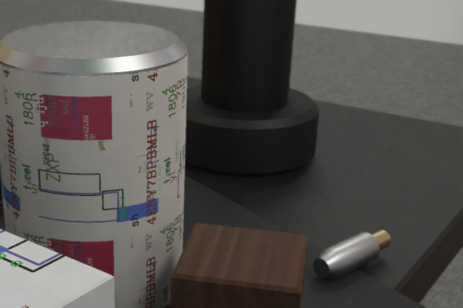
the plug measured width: 13 millimeters
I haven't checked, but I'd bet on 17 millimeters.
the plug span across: 13 millimeters
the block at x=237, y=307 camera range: 265 millimeters
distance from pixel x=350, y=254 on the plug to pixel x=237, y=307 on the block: 103 millimeters
